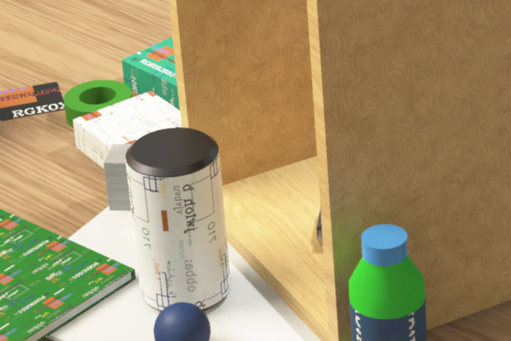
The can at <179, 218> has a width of 0.06 meters.
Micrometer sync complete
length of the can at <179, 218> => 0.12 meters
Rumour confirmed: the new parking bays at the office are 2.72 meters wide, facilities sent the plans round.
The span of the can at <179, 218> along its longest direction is 0.12 meters.
